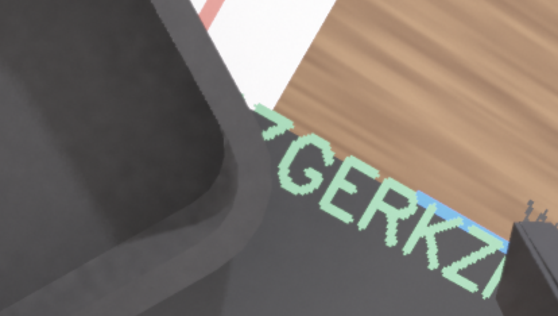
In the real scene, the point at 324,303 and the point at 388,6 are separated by 62 mm, point to point.
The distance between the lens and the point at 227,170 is 132 mm.
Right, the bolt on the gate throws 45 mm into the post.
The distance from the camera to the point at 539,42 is 149 mm.
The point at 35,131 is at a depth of 133 mm.
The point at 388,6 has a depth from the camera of 143 mm.
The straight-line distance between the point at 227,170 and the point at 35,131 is 37 mm.
